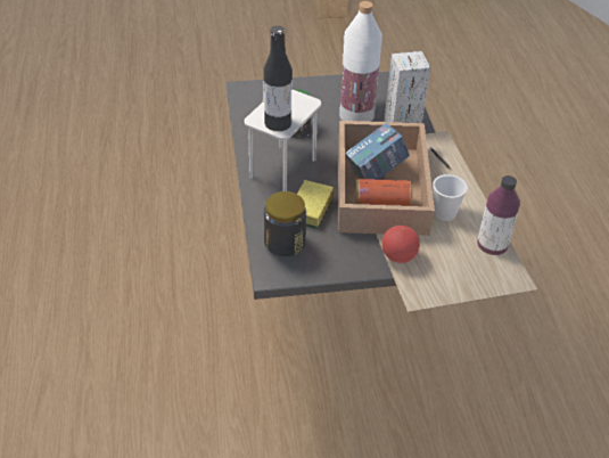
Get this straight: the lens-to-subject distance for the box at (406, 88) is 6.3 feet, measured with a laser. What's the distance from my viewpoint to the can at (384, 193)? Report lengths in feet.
approximately 5.8 feet
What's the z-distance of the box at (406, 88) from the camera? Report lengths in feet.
6.3 feet
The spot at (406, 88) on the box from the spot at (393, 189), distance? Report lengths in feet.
approximately 0.9 feet
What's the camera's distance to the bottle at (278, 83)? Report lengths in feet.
approximately 5.5 feet
